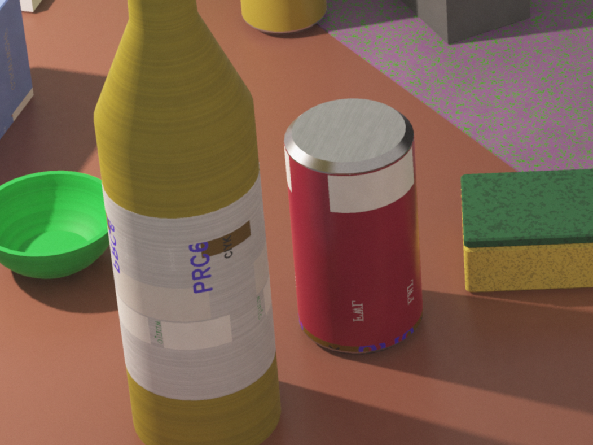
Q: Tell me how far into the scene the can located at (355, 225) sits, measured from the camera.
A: 1.39 meters
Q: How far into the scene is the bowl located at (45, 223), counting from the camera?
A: 1.55 meters
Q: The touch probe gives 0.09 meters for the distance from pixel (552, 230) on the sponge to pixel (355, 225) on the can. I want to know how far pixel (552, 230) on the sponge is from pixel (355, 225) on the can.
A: 0.09 meters
